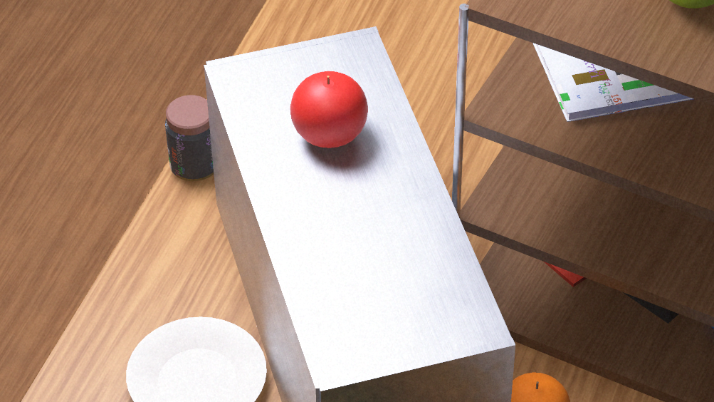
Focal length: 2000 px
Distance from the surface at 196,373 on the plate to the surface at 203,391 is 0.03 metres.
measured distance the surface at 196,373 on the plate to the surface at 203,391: 0.03 metres.
